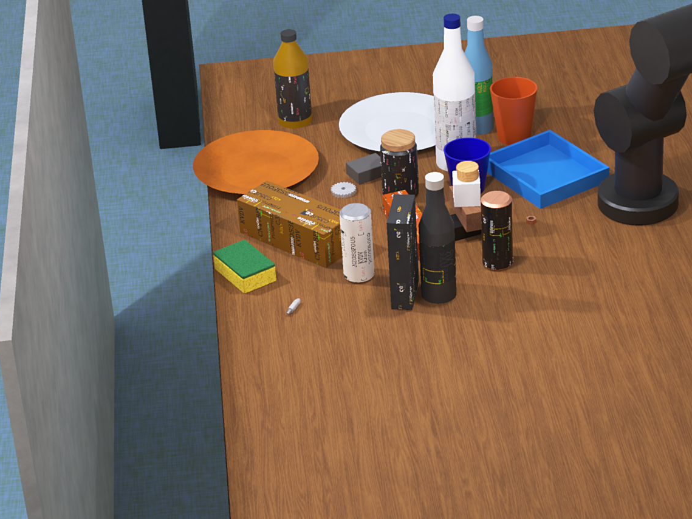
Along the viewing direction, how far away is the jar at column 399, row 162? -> Approximately 374 centimetres.
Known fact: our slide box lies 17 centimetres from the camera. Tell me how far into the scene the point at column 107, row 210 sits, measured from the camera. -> It's roughly 504 centimetres from the lens.
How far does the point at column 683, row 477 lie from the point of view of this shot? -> Roughly 309 centimetres.
